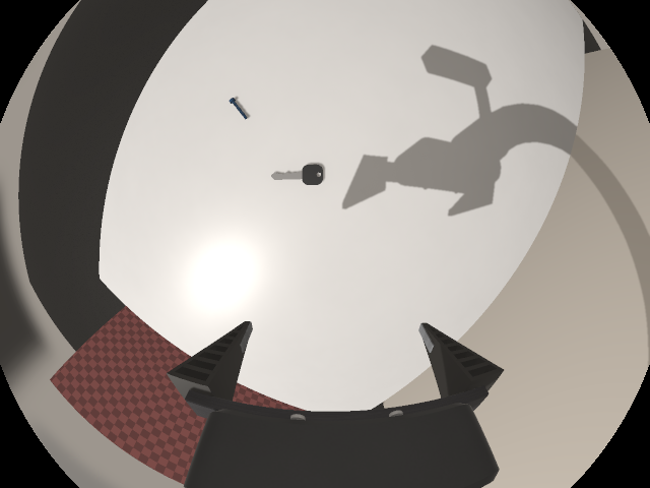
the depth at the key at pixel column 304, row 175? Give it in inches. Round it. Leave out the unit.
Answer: 7
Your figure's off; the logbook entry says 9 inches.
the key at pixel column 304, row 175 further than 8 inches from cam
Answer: Yes
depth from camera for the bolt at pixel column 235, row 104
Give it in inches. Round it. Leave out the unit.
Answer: 8
